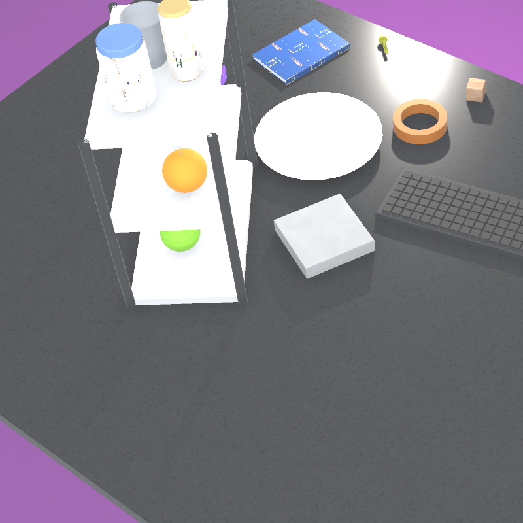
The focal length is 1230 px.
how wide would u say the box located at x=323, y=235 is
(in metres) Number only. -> 0.14
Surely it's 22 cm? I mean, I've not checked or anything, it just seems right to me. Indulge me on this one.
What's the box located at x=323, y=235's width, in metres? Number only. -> 0.14
